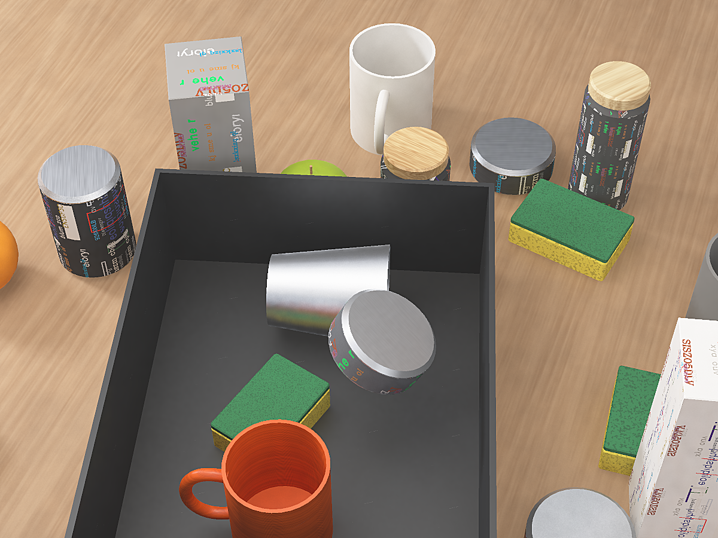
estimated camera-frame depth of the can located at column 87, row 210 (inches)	43.5
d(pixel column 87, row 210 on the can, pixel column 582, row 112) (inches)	18.2
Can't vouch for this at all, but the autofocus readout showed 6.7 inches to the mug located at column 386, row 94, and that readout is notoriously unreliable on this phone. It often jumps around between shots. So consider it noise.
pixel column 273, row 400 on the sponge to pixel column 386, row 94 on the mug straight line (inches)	13.5
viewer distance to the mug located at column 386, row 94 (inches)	47.7
